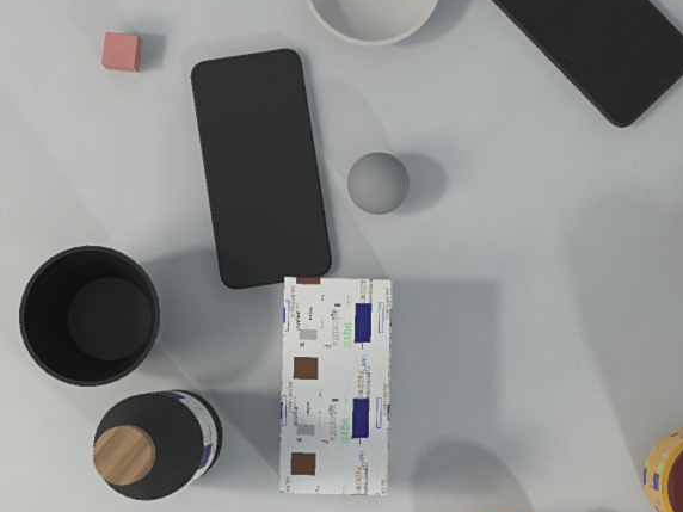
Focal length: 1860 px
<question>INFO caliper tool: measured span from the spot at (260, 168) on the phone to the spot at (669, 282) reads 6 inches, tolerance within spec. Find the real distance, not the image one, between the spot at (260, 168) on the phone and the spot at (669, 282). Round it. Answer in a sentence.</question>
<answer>I get 6 inches.</answer>
